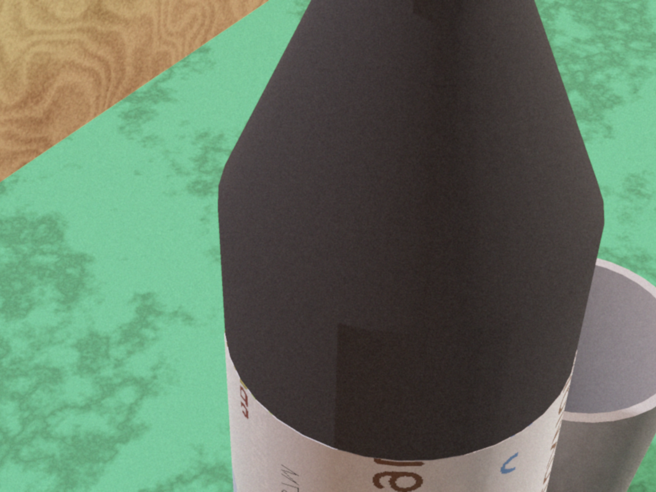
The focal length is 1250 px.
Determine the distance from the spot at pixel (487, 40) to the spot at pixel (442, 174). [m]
0.023
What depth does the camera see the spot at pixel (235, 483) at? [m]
0.294
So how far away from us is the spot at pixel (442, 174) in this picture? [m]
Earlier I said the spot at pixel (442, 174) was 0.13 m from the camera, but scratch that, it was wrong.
0.21
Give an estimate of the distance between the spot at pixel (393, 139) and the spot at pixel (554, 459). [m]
0.165
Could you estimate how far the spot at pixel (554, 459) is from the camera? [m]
0.345
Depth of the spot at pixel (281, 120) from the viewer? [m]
0.222
